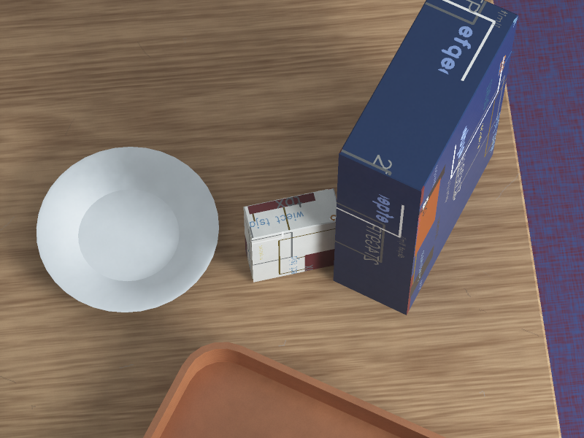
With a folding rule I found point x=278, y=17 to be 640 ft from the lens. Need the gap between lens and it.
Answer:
It looks closer to 5.9 ft, so I'd double-check that 640 ft.
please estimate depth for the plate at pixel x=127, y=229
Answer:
5.6 ft
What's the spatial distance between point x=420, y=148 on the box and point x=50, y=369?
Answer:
1.2 ft
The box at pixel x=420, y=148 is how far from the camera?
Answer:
4.9 ft
